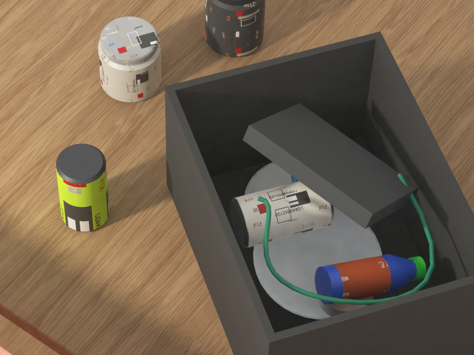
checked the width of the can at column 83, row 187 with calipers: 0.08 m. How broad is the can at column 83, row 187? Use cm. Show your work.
Real span = 8.0 cm (as stated)
Answer: 8.0 cm
